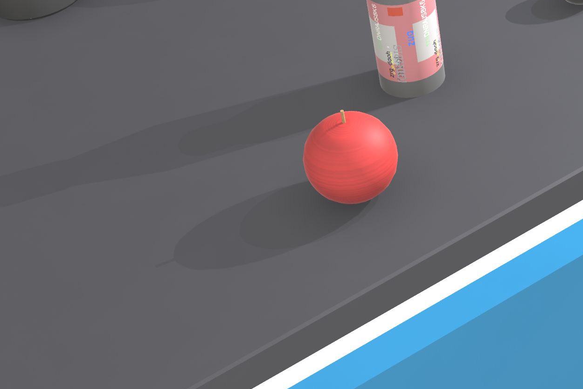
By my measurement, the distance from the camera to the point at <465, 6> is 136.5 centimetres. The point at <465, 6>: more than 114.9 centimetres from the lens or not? Yes.
